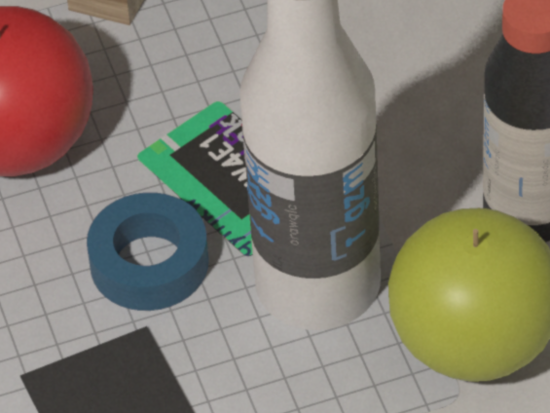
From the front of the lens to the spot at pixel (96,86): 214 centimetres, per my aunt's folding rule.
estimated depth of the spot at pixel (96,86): 214 centimetres
